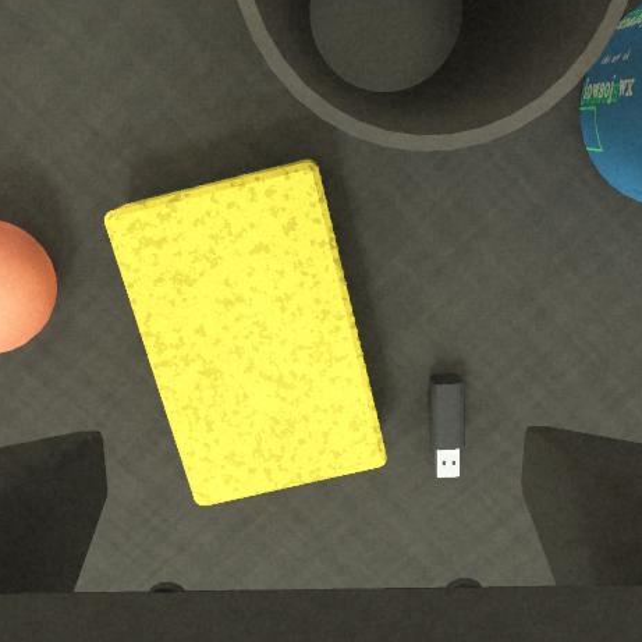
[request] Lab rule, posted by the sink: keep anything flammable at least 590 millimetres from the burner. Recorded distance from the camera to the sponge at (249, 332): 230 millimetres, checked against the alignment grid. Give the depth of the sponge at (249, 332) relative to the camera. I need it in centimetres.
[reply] 23 cm
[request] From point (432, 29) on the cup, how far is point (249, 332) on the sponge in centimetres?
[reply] 11.1 cm
